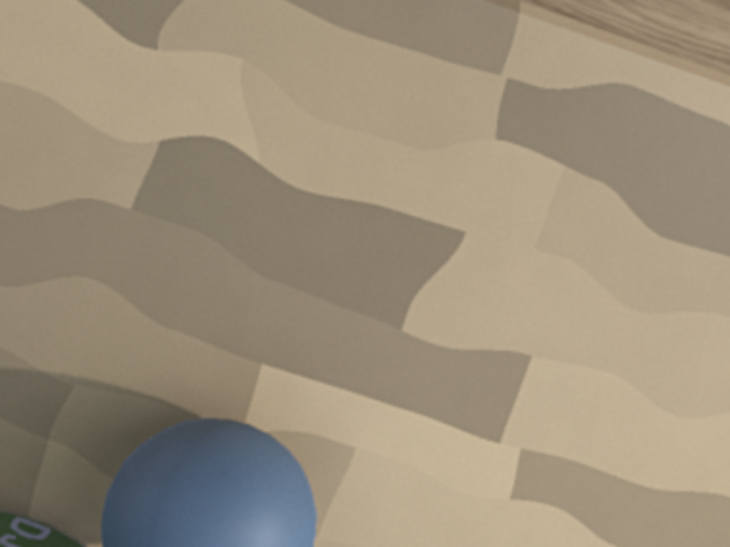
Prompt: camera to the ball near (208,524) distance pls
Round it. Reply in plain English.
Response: The z-distance from the camera to the ball near (208,524) is 18 cm.

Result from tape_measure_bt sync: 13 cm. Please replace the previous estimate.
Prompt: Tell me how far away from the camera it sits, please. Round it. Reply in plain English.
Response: Seen from the camera, the ball near (208,524) lies at a depth of 13 cm.

